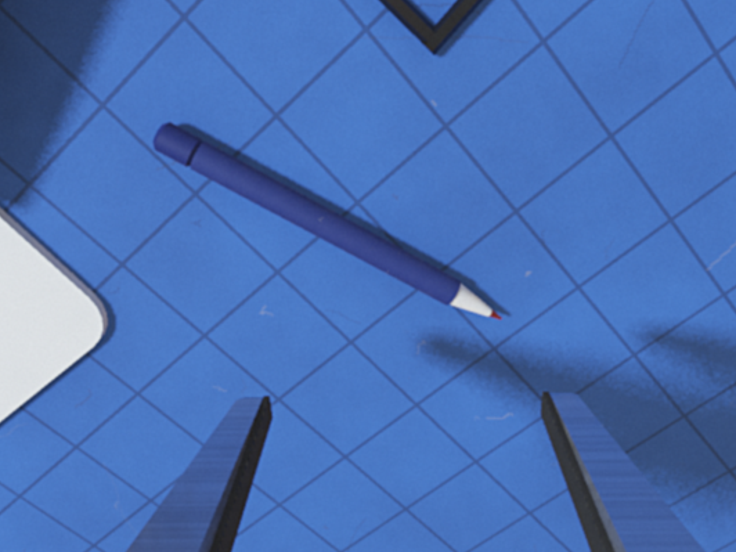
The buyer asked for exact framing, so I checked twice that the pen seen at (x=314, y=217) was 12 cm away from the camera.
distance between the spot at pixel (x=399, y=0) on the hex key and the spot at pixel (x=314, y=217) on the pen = 5 cm
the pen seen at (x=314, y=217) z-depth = 12 cm
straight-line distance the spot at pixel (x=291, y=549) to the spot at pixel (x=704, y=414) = 13 cm
